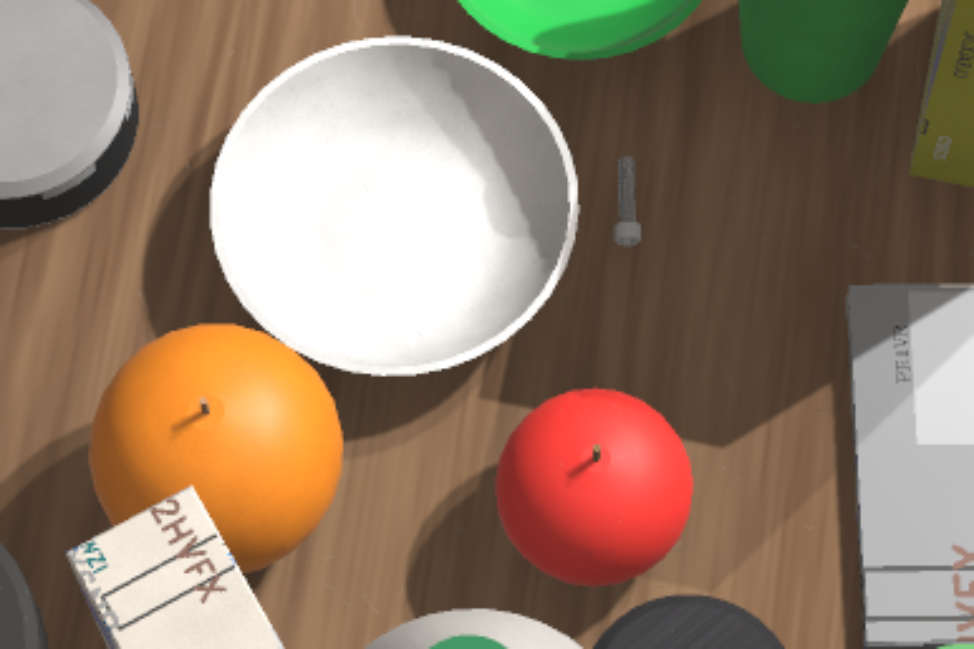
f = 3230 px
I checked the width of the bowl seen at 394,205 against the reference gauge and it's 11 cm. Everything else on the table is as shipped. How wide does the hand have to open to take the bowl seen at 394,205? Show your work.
Actual size = 11.0 cm (given)
There's nothing to calculate: the width is 11.0 cm.
